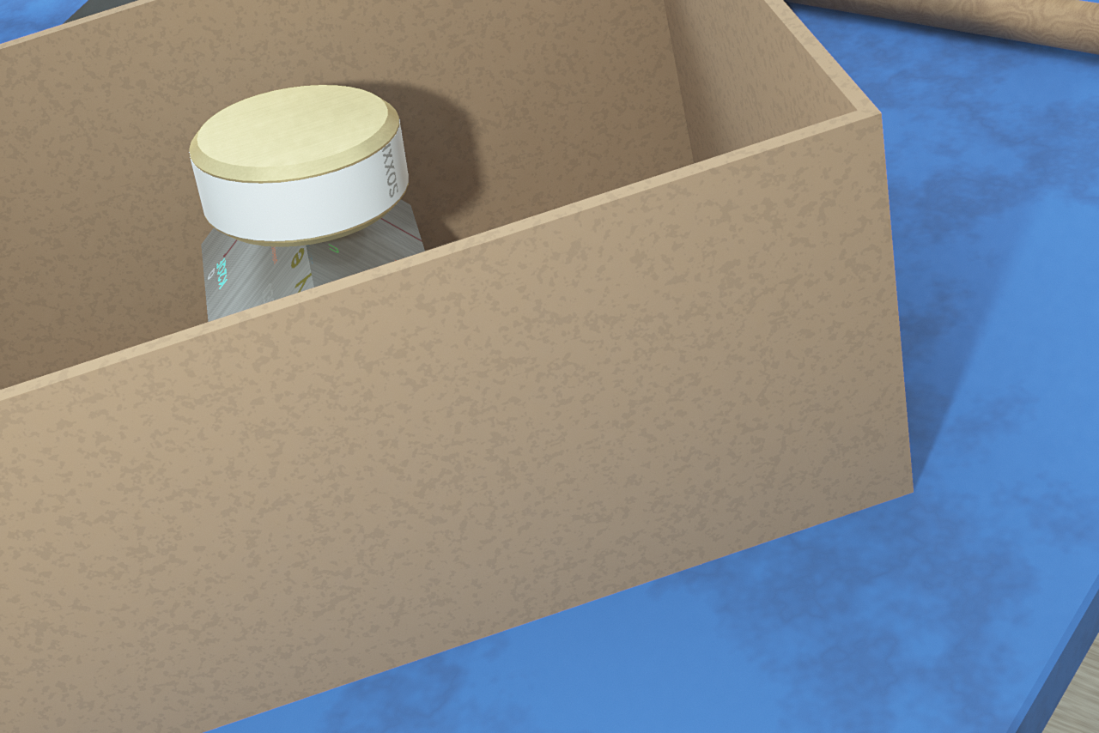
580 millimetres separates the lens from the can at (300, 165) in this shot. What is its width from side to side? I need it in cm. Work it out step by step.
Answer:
Depth = 58.0 cm (your figure)
Endpoints: (197, 185), (403, 146)
Size in the image = sqrt((403 - 197)^2 + (185 - 146)^2) = 210 px
Focal length ≈ 1470 px
True size = depth * size in the image / focal length = 58.0 * 210 / 1470 = 8.3 cm
